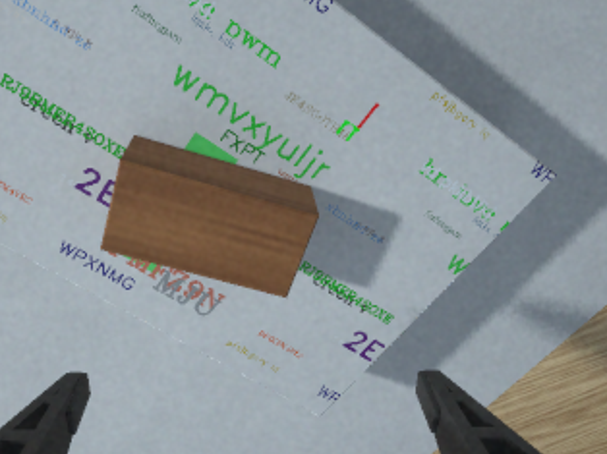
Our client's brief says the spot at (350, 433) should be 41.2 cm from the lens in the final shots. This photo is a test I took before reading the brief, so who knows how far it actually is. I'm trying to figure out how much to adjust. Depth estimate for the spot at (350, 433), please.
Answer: about 34.4 cm
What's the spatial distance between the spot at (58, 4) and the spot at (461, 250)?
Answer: about 17.3 cm
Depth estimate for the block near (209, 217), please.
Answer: about 19.3 cm
